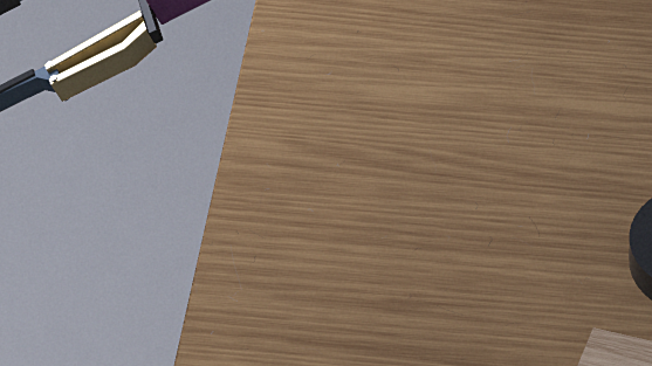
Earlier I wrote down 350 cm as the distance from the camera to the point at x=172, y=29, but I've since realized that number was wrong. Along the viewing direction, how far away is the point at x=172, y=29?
482 cm

